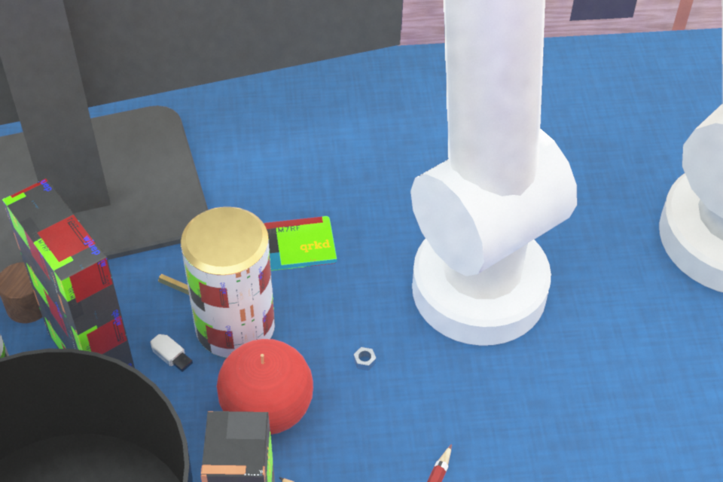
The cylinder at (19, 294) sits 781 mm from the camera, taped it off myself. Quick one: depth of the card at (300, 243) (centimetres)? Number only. 84.9
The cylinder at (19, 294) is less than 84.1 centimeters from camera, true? Yes
